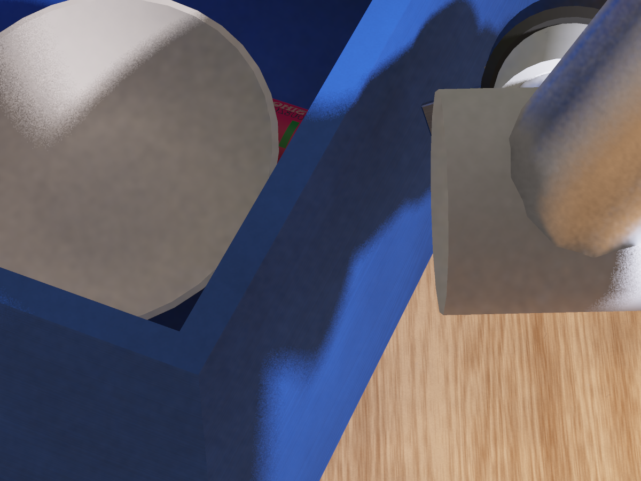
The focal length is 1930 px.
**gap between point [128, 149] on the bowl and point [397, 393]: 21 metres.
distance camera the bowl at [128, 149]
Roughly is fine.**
0.91 metres.

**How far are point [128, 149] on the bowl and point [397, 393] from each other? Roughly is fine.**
About 0.17 metres, going by the photo. Is 21 metres a typo?

